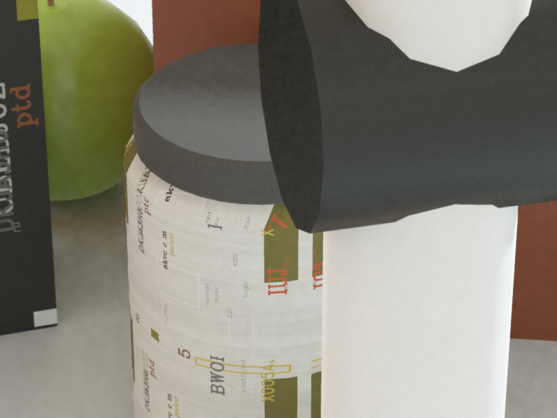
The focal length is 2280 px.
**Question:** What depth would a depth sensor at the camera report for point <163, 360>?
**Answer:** 0.711 m

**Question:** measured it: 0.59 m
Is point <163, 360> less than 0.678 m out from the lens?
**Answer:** Yes

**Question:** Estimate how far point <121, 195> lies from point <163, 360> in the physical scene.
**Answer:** 0.151 m

